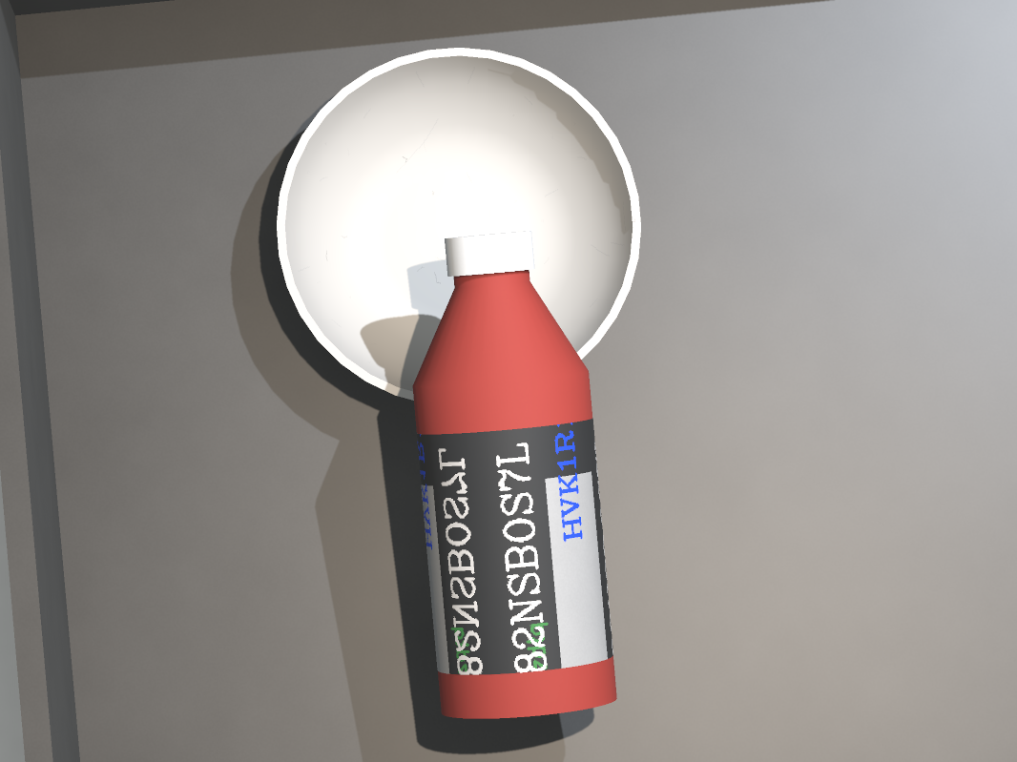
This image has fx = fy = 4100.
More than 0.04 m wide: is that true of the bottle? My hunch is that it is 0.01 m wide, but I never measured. yes
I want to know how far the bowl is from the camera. about 1.48 m
